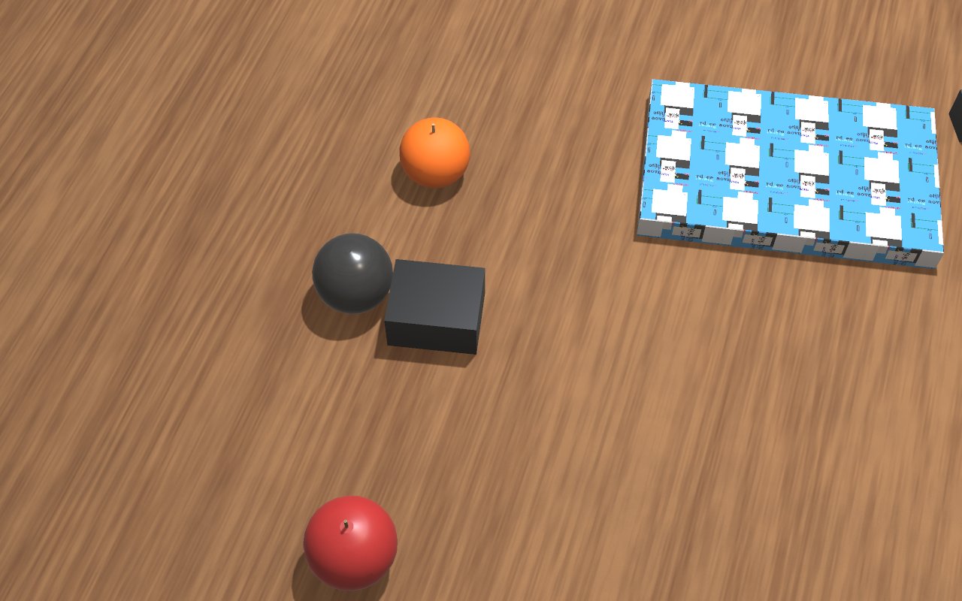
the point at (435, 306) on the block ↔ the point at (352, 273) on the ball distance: 2.8 inches
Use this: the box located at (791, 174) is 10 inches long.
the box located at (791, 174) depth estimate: 43.2 inches
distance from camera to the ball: 39.5 inches
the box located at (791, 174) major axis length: 10 inches
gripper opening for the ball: 2.5 inches
